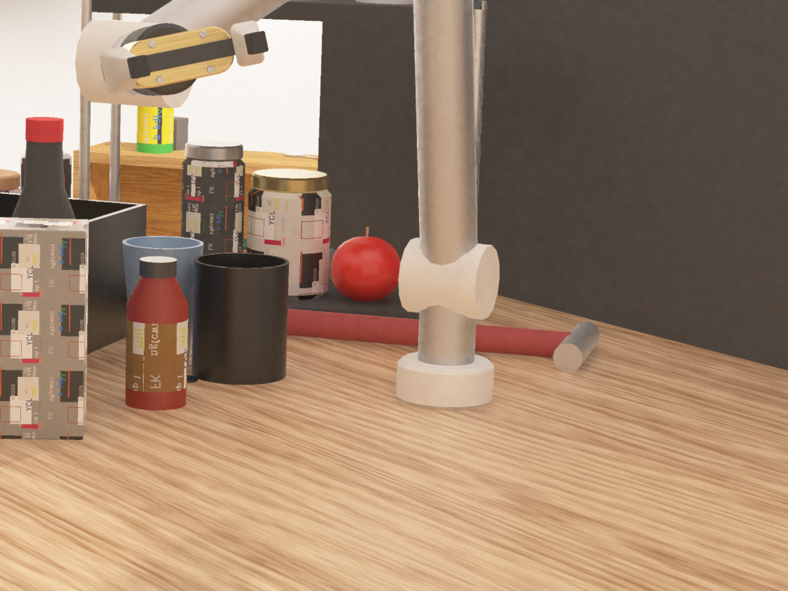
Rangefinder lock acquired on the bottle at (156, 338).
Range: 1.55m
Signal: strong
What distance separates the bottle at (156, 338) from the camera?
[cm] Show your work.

Distance from the camera ≈ 155.0 cm (your figure)
Answer: 155.0 cm
